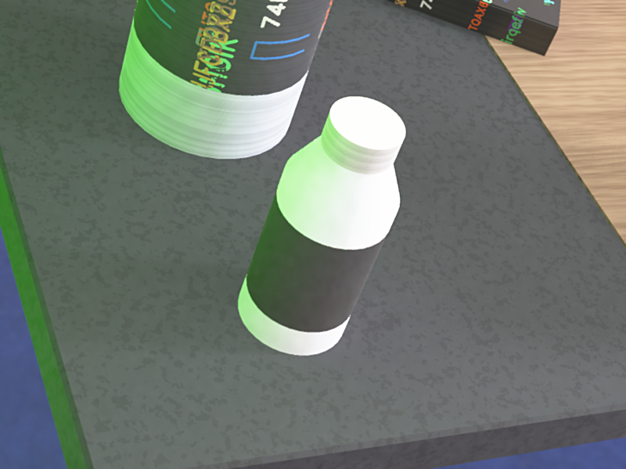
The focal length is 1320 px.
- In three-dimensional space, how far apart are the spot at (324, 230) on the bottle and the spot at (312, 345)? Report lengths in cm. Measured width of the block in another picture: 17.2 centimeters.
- 6.8 centimeters
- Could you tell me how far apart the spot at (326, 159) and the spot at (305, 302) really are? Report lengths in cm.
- 6.5 centimeters
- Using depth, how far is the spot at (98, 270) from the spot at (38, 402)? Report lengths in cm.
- 105 centimeters
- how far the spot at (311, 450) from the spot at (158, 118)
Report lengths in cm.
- 18.7 centimeters
